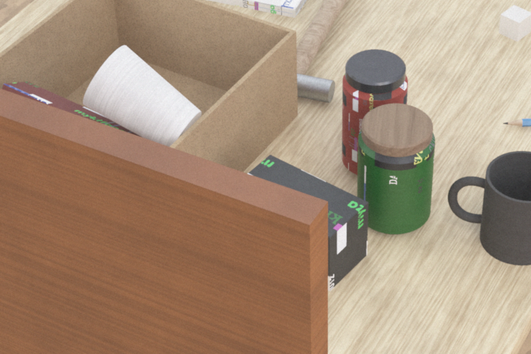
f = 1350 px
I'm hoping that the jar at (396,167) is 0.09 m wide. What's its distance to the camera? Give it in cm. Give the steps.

Physical span ≈ 7.7 cm
Opposite edges: (358, 167), (433, 170)
Span in the image = √((433 - 358)² + (170 - 167)²) = 75 px
Distance from the camera = focal length × physical span / span in the image = 1350 × 7.7 / 75 = 138.6 cm
